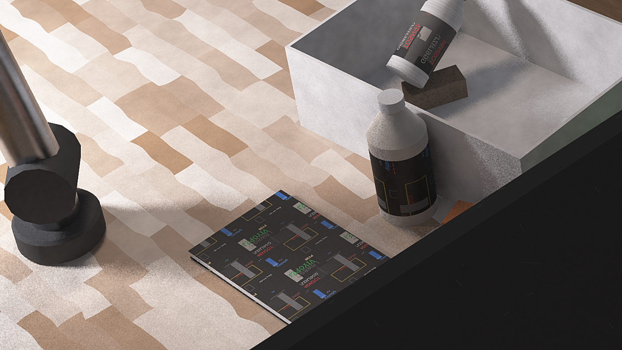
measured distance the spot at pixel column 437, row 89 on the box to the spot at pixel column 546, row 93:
13 centimetres.
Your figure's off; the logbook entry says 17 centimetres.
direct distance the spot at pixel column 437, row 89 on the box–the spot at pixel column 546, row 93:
17 centimetres.
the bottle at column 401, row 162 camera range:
311 centimetres.
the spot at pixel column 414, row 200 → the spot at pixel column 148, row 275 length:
41 centimetres.
